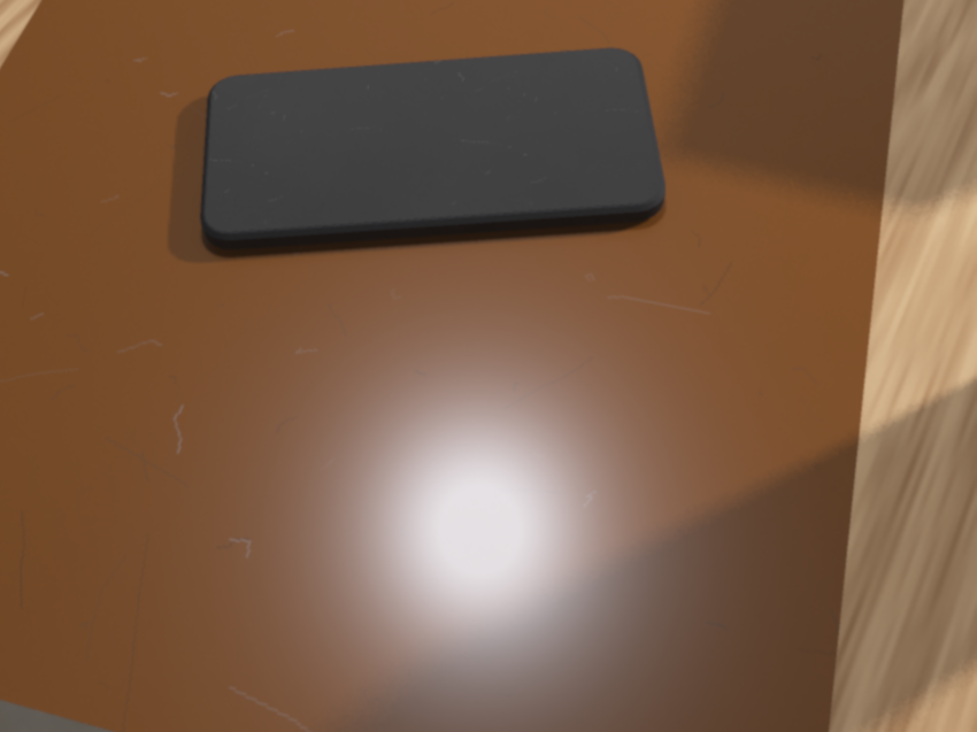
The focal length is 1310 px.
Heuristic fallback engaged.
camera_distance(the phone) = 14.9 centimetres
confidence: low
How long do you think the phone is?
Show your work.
Depth ≈ 43.0 cm
Edges: (203, 163), (654, 132)
Size in pixels = √((654 − 203)² + (163 − 132)²) = 452 px
True size = depth × size in pixels / focal length = 43.0 × 452 / 1310 = 14.8 cm
